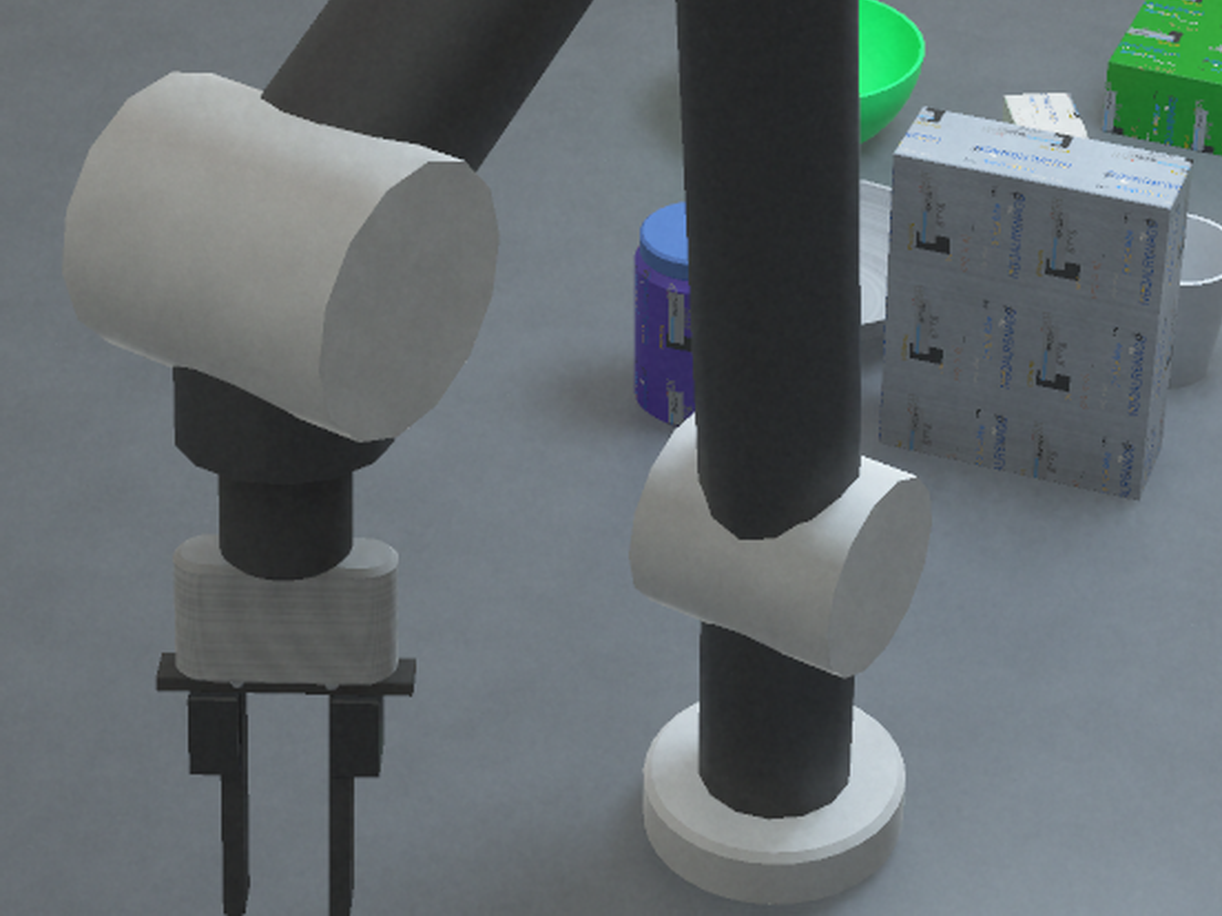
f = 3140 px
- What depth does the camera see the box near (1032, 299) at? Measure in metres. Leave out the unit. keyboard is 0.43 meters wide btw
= 1.81
